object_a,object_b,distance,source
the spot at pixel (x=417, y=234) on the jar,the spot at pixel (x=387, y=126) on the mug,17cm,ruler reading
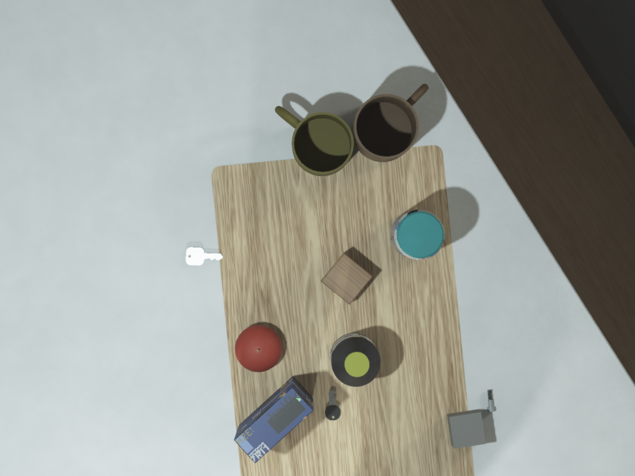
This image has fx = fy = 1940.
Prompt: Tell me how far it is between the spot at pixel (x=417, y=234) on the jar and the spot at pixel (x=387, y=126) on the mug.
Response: 17cm

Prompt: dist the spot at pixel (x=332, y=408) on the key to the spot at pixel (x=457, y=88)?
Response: ~71cm

